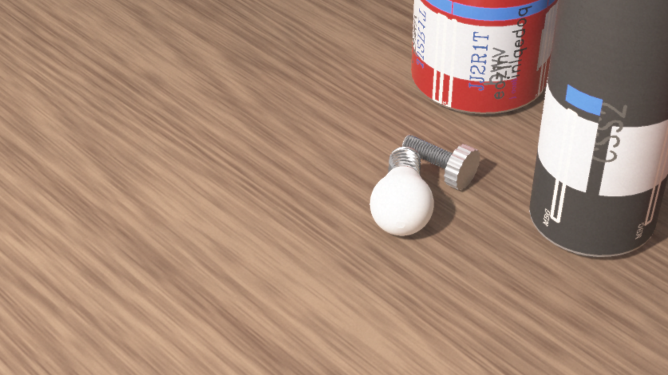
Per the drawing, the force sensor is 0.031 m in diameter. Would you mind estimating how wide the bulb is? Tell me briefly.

I'd say 0.024 m.

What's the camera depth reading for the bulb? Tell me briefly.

I'd say 0.47 m.

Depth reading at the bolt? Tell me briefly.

0.497 m.

